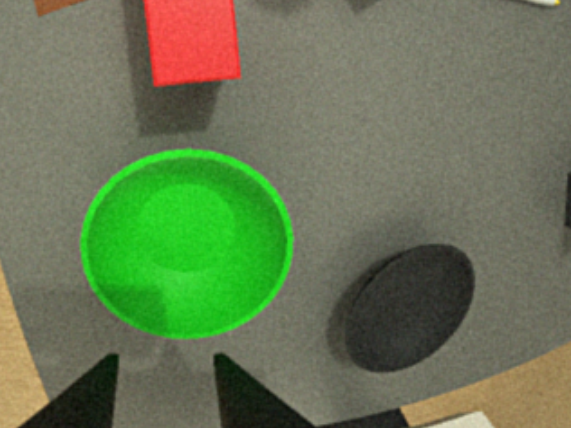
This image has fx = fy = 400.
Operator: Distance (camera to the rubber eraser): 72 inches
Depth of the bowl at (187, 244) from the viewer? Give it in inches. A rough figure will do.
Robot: approximately 8 inches
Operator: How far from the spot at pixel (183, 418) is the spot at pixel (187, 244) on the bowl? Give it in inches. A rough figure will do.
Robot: approximately 6 inches
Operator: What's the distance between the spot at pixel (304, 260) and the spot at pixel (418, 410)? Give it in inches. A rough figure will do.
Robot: approximately 75 inches
